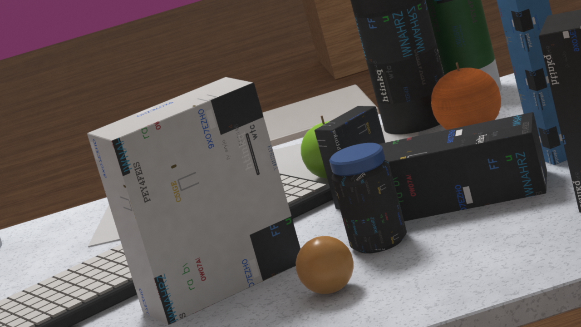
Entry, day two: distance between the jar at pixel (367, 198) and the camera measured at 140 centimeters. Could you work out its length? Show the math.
Depth = 140.0 cm, as given
Endpoints: (353, 145), (381, 251)
Span in the image = √((381 - 353)² + (251 - 145)²) = 110 px
Focal length ≈ 1820 px
True span = depth × span in the image / focal length = 140.0 × 110 / 1820 = 8.5 cm
